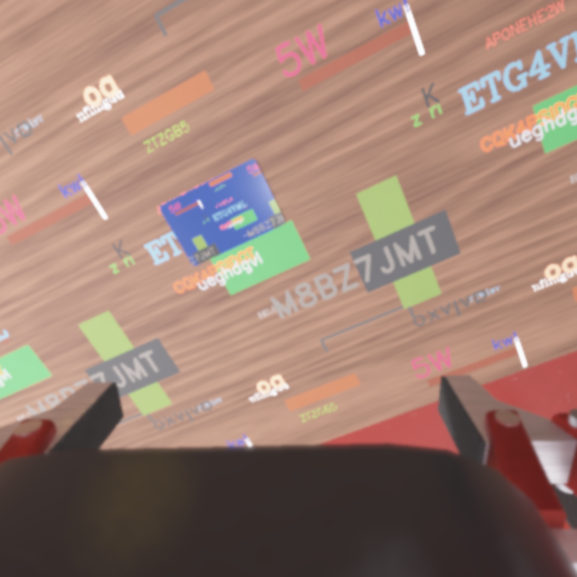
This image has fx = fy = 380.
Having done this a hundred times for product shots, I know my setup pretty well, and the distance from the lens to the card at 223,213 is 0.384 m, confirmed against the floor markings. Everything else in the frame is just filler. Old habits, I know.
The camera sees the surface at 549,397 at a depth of 1.573 m.
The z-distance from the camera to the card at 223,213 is 0.384 m.
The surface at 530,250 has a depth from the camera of 0.363 m.
